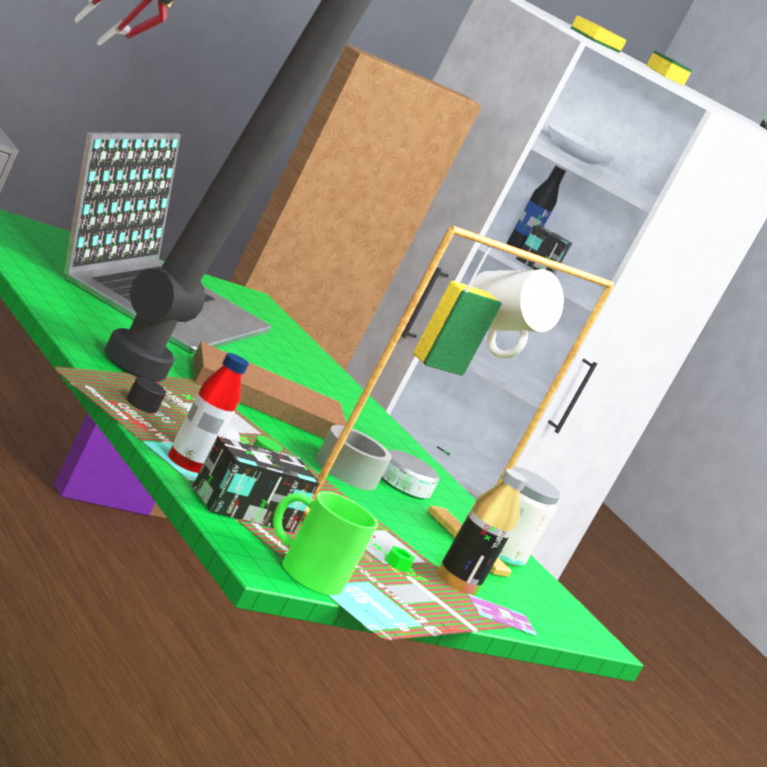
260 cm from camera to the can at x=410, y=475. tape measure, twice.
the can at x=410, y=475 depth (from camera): 260 cm.
